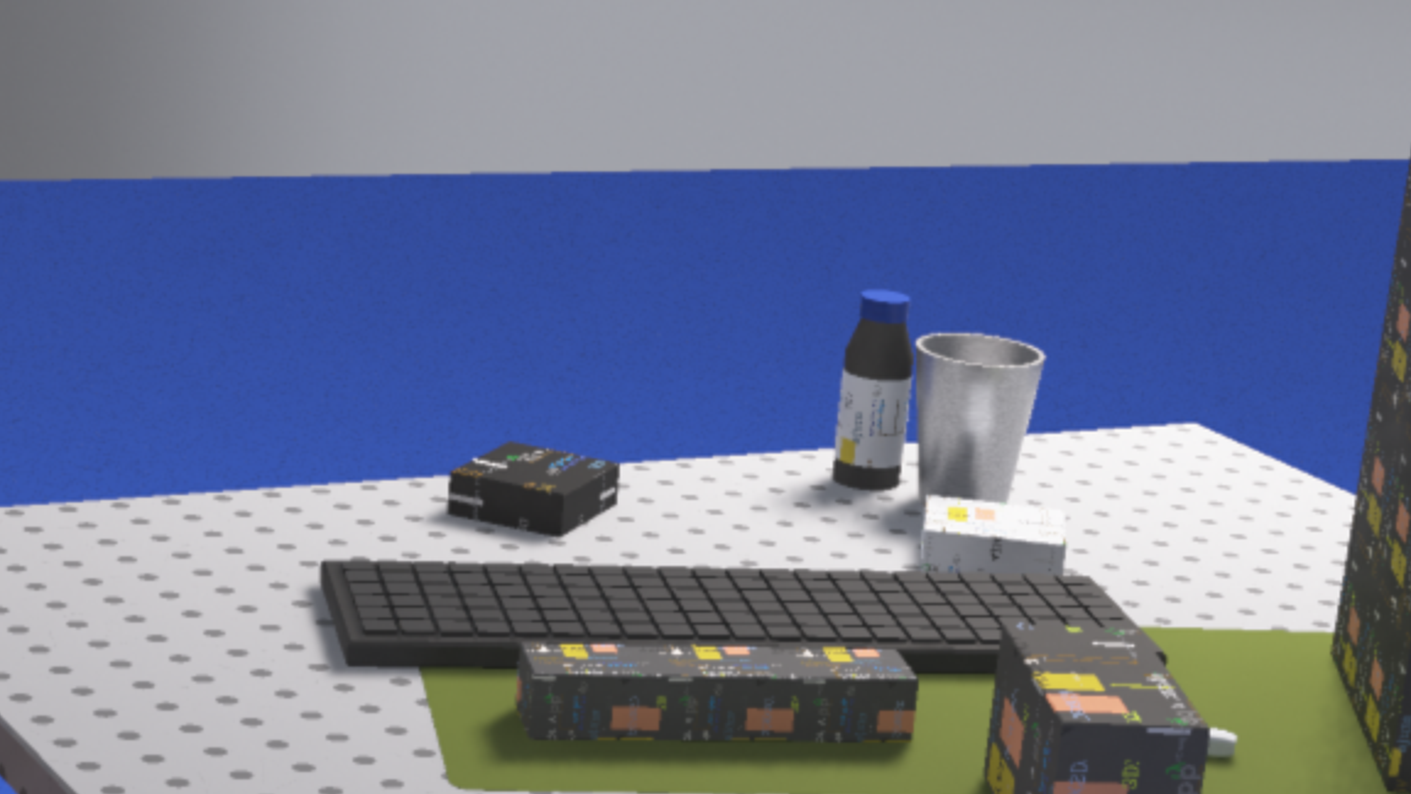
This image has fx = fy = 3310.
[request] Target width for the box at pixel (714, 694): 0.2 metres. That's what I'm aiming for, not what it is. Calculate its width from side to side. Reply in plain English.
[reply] Somewhere near 0.05 metres.
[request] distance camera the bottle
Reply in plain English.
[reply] The bottle sits about 2.02 metres away.
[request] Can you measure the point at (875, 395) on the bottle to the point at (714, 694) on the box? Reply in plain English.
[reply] Roughly 0.47 metres in a straight line.
